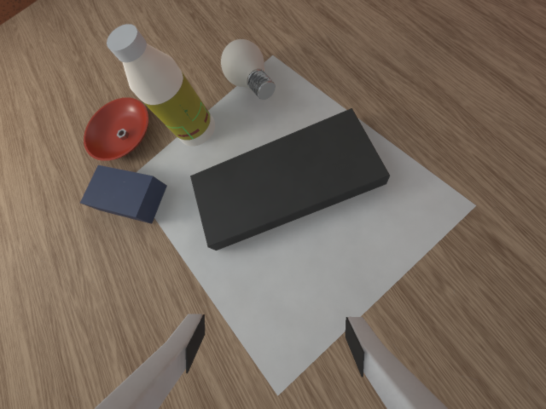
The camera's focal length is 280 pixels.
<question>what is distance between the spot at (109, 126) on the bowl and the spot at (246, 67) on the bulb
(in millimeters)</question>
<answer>223 millimeters.</answer>
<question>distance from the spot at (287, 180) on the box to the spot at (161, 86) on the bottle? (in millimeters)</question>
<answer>154 millimeters.</answer>
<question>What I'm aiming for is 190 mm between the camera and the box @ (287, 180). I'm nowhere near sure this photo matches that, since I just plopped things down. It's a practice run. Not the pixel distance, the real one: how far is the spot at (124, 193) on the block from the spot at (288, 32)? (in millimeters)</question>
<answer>310 millimeters.</answer>
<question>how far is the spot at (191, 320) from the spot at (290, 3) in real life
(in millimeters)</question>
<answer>456 millimeters.</answer>
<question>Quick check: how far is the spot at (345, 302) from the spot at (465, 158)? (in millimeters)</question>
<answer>193 millimeters.</answer>
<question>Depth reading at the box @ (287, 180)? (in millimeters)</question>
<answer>297 millimeters.</answer>
